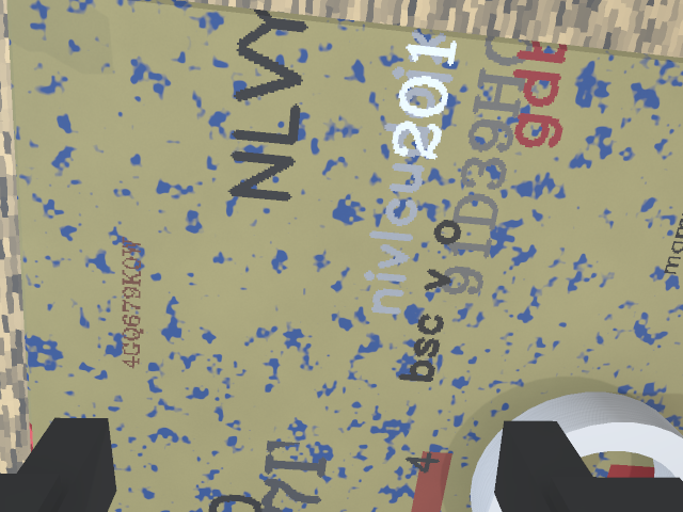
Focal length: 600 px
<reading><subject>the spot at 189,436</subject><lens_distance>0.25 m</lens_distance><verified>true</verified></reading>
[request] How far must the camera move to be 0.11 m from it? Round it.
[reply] 0.14 m
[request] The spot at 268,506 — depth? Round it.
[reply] ~0.26 m
